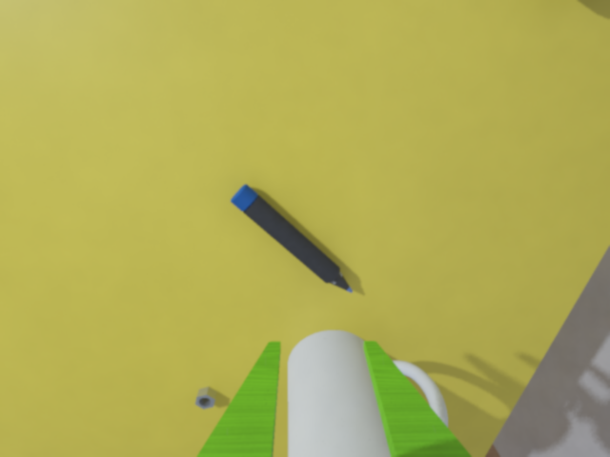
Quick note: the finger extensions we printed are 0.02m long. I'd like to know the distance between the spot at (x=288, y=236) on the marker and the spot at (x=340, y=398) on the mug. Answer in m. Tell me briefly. Straight line: 0.11m.
